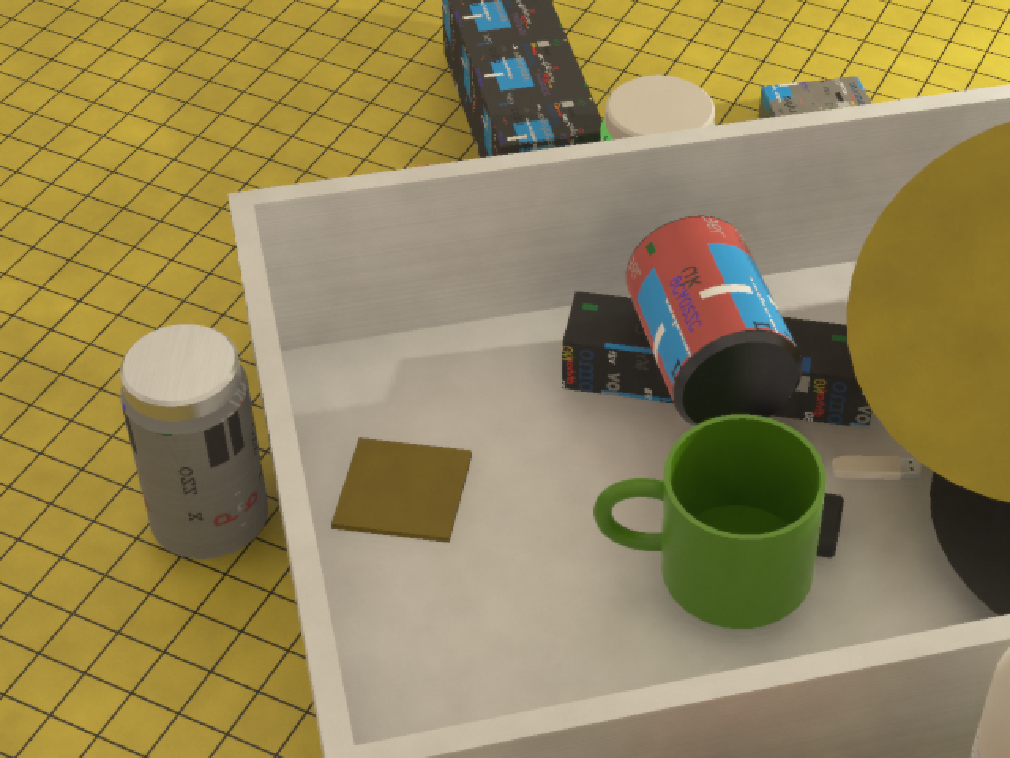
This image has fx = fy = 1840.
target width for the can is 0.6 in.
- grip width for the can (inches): 2.8
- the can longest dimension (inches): 4.8
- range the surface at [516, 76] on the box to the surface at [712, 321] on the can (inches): 12.5
